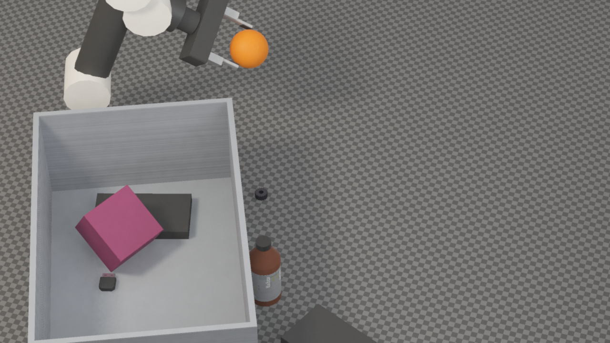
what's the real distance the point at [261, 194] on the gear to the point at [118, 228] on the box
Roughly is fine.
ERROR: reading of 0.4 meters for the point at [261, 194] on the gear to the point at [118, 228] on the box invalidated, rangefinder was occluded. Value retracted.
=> 0.3 meters
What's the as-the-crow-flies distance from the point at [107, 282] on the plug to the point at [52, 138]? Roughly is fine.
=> 0.3 meters
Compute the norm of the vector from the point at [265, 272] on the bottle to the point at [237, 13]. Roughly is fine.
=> 0.6 meters
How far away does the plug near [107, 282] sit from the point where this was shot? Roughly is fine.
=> 3.1 meters
